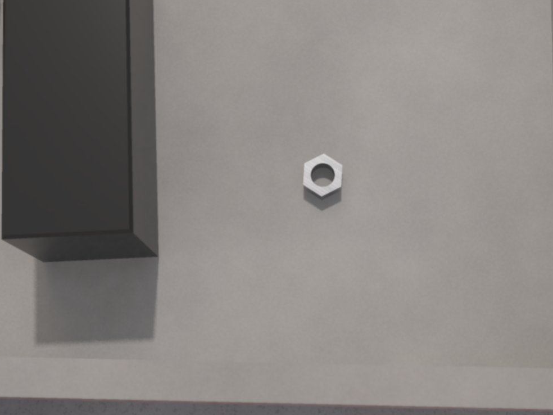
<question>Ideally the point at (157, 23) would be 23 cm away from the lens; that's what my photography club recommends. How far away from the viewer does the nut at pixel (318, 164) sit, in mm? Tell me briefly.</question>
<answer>Its depth is about 361 mm.</answer>
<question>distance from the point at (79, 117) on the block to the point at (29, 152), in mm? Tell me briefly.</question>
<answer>I get 18 mm.</answer>
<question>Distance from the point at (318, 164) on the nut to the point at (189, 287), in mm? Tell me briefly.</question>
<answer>About 60 mm, straight-line.</answer>
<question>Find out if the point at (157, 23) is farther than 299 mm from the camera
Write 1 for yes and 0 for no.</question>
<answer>1</answer>
